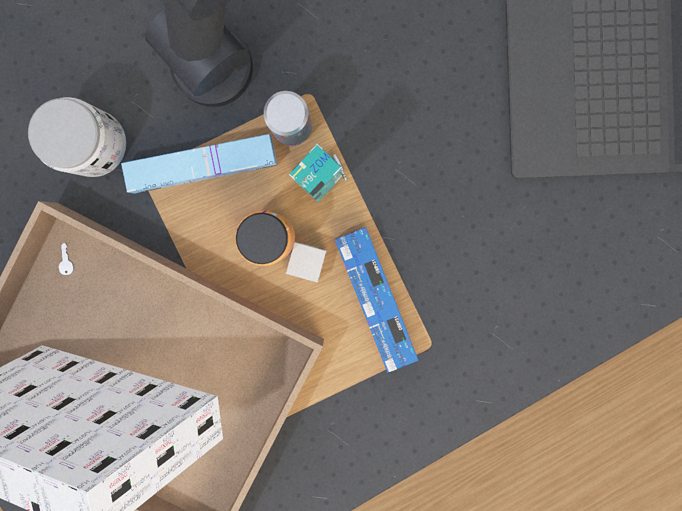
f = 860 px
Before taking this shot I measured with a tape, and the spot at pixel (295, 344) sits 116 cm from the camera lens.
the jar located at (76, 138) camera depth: 103 cm.
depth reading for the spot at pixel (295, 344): 116 cm.
